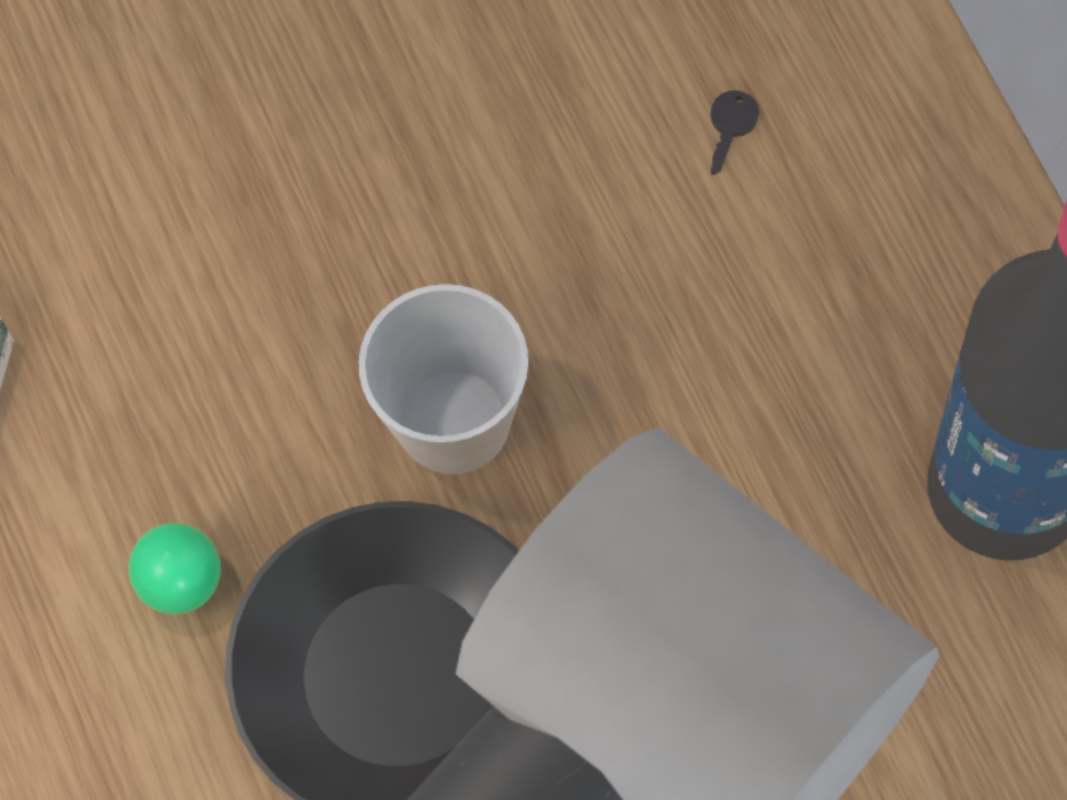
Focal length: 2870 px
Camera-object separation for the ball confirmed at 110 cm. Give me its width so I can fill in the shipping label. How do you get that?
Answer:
Distance from the camera ~ 110.0 cm, as given
Edges: (129, 568), (219, 568)
Apparent span = 219 - 129 = 90 px
Real span = distance from the camera * apparent span / focal length = 110.0 * 90 / 2870 = 3.4 cm
